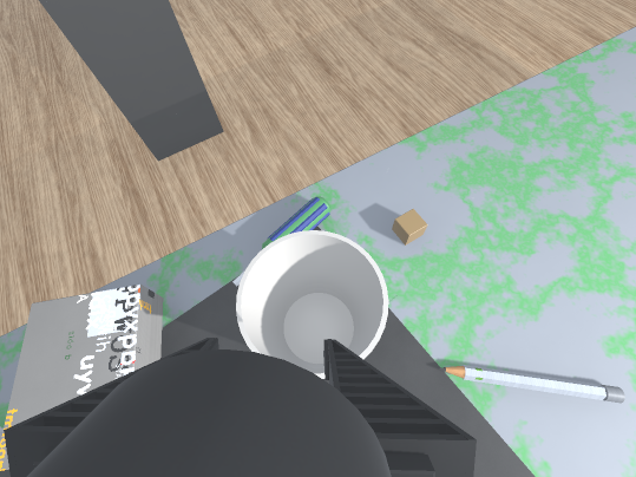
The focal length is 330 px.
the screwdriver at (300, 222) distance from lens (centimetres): 30
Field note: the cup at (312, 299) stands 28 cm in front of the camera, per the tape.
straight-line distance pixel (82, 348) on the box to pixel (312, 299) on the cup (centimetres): 18
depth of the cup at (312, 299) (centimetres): 28
